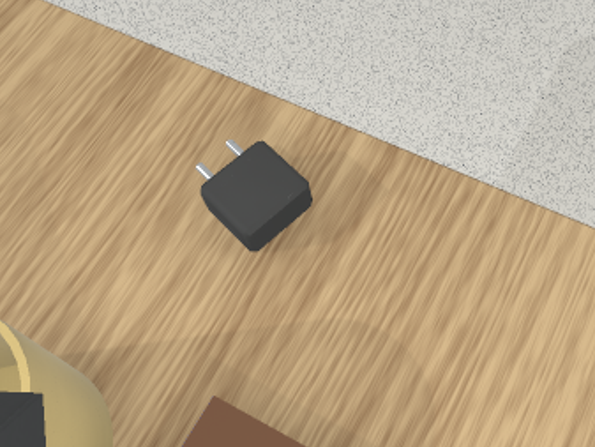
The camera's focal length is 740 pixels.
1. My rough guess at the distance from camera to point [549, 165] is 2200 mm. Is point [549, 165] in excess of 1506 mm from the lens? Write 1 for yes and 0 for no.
0
